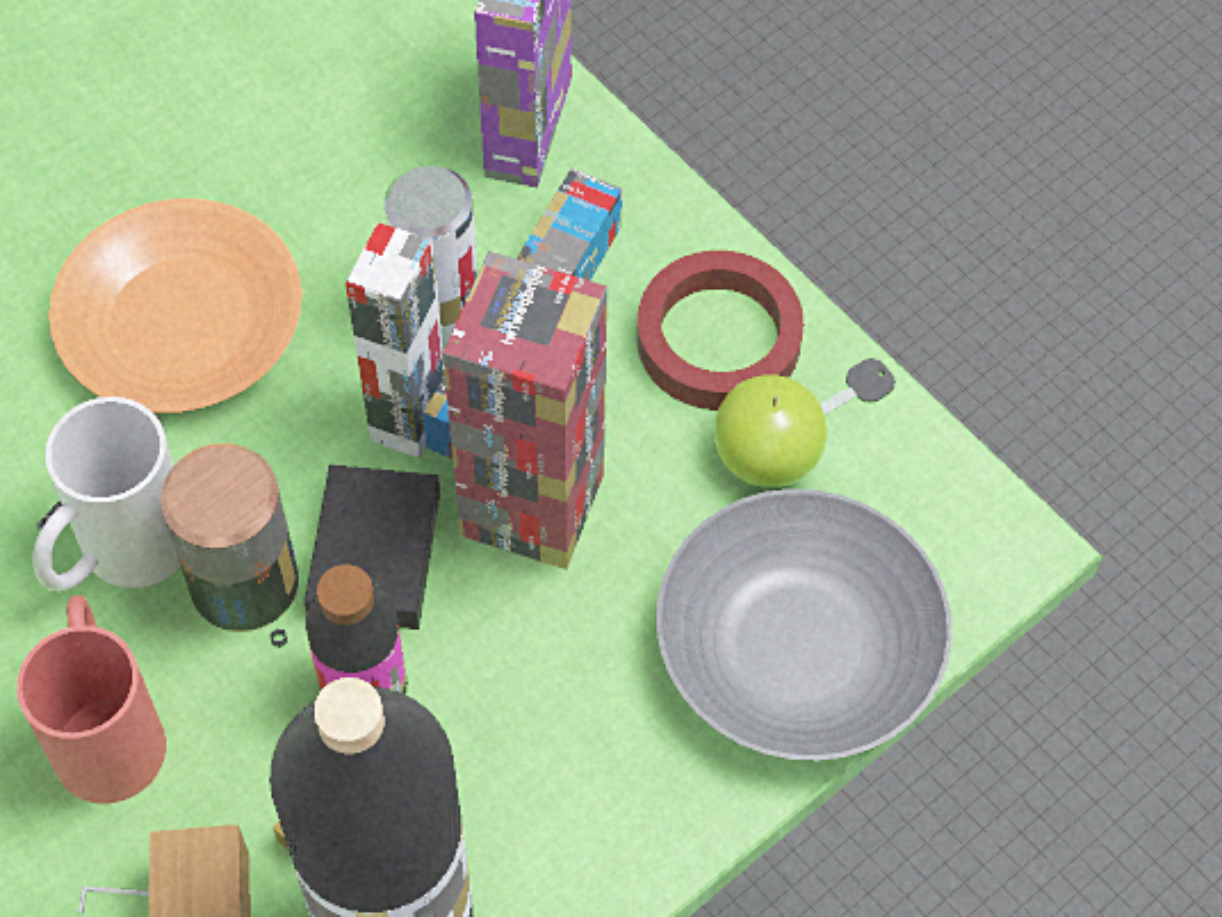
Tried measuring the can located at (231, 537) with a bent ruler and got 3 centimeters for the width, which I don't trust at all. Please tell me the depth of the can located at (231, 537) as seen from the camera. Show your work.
Actual span: about 6.4 cm
Edge pixels: (176, 555), (284, 519)
Span in pixels = sqrt((284 - 176)^2 + (555 - 519)^2) = 114 px
Focal length: about 2350 px
Distance = focal length * actual span / span in pixels = 2350 * 6.4 / 114 = 131.9 cm
